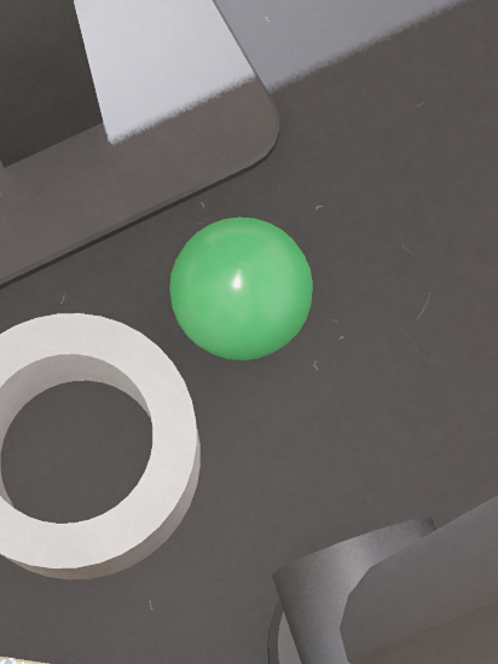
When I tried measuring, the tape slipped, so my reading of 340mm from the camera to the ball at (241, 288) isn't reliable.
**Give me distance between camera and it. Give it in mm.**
570mm.

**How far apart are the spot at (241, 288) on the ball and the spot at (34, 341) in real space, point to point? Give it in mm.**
97mm.

